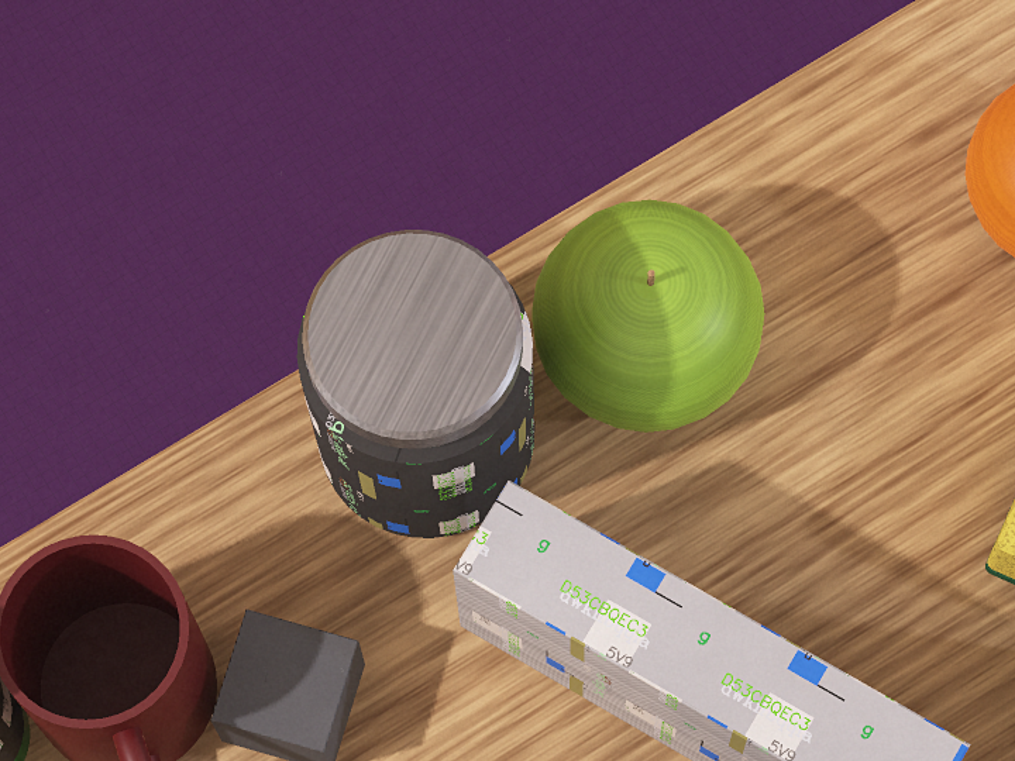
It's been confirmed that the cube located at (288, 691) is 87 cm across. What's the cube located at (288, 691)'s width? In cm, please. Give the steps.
87 cm can't be right, so I'll go by the picture.
Distance ≈ 114.9 cm
Edge pixels: (225, 672), (350, 708)
Size in pixels = √((350 - 225)² + (708 - 672)²) = 130 px
Focal length ≈ 3290 px
True size = distance · size in pixels / focal length = 114.9 · 130 / 3290 = 4.5 cm
